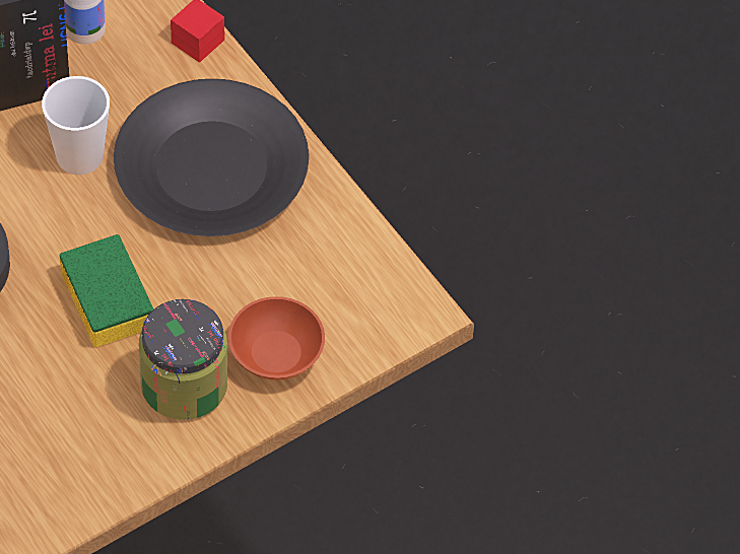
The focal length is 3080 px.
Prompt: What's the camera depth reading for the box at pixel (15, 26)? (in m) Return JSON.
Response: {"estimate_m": 3.14}

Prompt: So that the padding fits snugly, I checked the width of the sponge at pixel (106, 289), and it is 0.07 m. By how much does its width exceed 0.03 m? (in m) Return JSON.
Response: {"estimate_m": 0.04}

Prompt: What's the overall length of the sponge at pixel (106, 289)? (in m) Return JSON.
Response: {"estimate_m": 0.11}

